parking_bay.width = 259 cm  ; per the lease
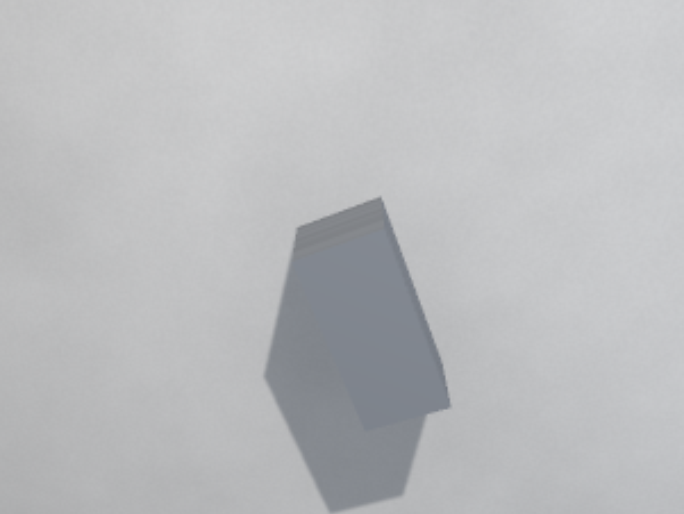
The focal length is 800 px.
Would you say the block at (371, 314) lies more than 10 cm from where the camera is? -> yep
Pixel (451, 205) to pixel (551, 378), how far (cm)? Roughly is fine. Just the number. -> 4
